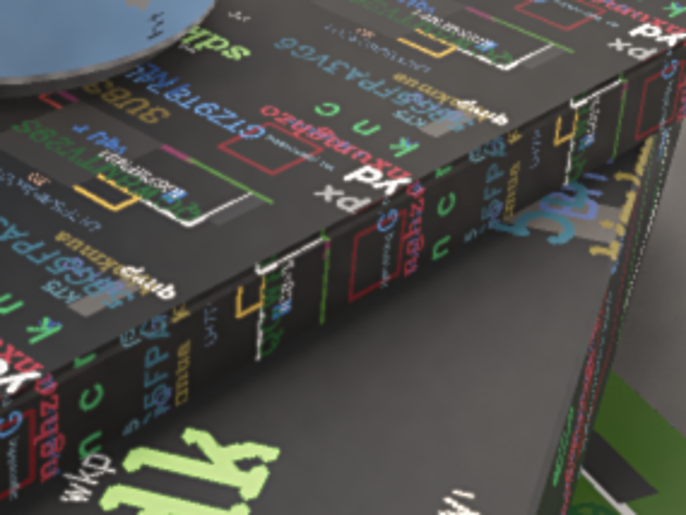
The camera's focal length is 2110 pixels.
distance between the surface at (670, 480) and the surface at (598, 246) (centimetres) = 4
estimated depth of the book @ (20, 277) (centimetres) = 22
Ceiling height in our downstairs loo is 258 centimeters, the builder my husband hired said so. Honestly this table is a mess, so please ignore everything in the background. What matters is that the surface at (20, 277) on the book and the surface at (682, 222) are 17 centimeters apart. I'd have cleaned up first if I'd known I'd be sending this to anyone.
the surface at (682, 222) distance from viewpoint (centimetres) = 37
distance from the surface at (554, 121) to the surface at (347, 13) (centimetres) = 4
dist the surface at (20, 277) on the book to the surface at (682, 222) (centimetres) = 17
